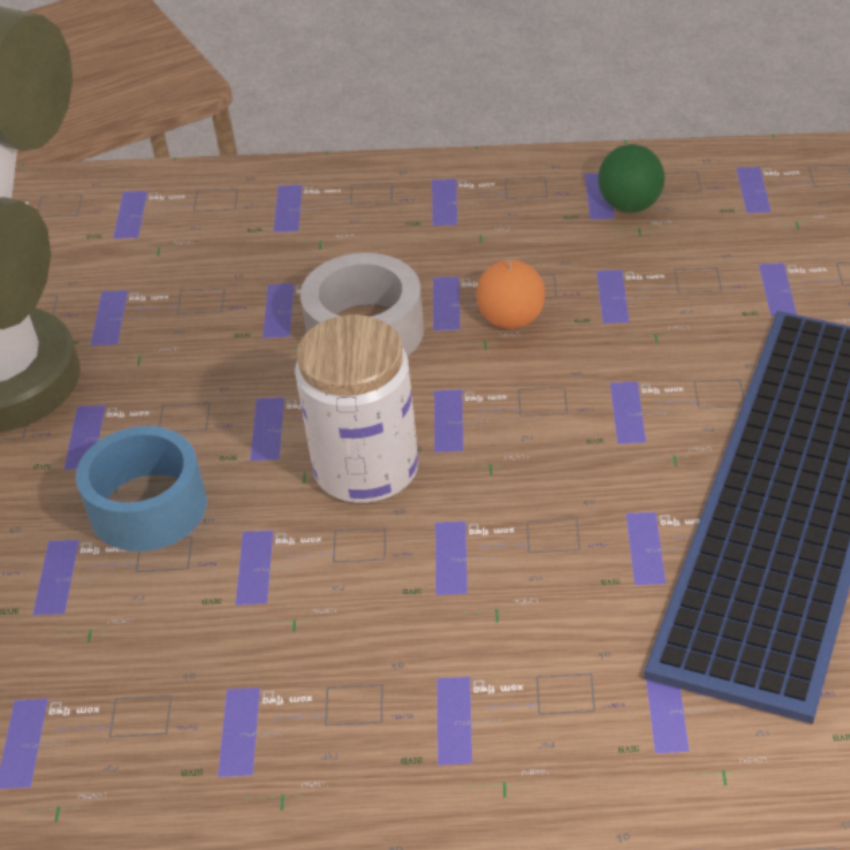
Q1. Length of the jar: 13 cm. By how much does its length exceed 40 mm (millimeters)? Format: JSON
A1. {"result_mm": 90}

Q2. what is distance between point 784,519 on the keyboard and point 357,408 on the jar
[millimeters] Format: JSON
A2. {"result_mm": 302}

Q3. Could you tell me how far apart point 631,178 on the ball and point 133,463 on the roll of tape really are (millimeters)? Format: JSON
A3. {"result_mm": 469}

